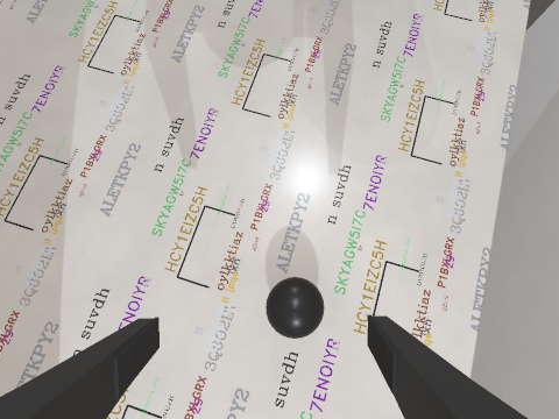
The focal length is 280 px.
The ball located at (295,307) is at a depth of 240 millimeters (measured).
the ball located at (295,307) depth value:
240 millimeters
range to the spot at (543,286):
666 millimeters
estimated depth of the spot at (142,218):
325 millimeters
